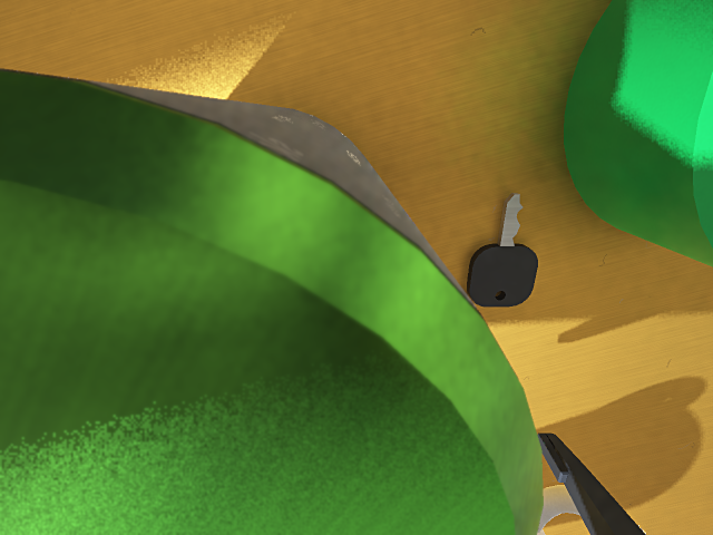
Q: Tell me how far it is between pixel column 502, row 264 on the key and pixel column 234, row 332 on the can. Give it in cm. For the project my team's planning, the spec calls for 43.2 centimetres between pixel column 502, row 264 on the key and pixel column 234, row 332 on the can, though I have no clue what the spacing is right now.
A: About 13.2 centimetres.
